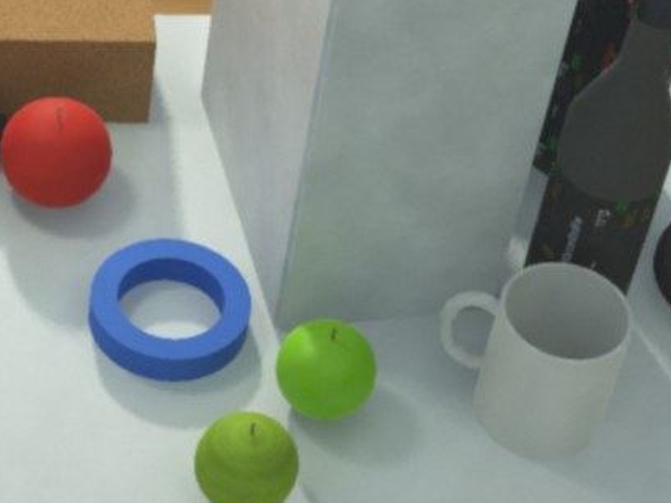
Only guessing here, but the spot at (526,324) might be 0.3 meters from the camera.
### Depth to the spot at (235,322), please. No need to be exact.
About 1.6 meters.

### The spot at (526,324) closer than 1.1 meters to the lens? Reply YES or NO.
NO.

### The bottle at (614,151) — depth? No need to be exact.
About 1.6 meters.

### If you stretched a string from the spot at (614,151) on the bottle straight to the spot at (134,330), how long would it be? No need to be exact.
About 0.3 meters.

